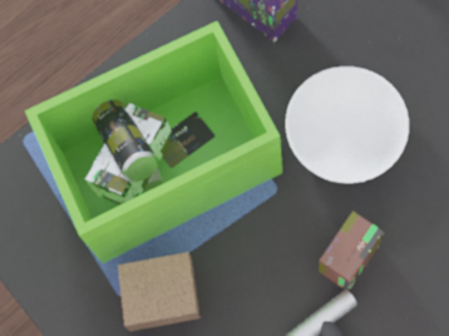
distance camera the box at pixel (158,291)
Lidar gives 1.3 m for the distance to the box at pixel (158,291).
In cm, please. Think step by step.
Distance from the camera: about 130.0 cm, as given
Answer: 130.0 cm
